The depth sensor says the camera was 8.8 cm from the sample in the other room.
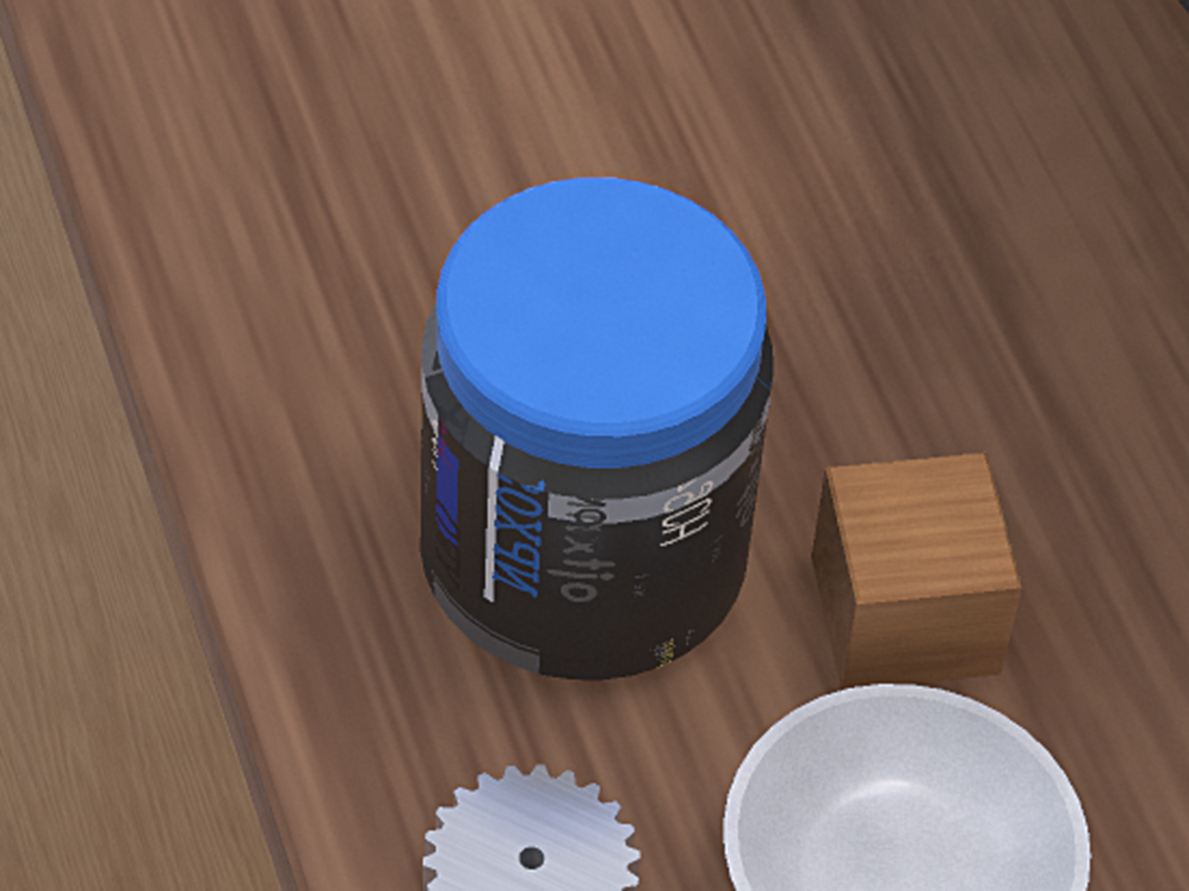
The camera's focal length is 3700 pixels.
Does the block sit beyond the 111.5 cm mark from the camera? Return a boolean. False
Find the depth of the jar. About 74.9 cm
